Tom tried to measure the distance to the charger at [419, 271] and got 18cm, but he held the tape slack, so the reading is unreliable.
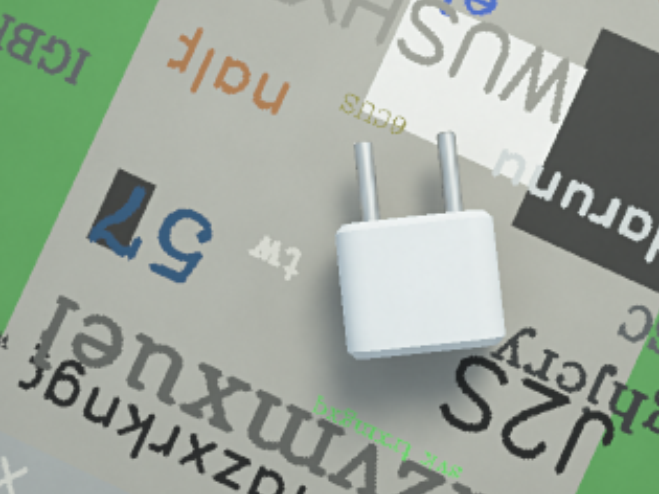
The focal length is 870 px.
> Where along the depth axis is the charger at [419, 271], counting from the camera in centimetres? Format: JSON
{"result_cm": 18.7}
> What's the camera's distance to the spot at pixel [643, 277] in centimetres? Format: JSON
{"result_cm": 20.1}
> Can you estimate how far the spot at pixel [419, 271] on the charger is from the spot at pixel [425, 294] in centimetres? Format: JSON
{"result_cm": 0.5}
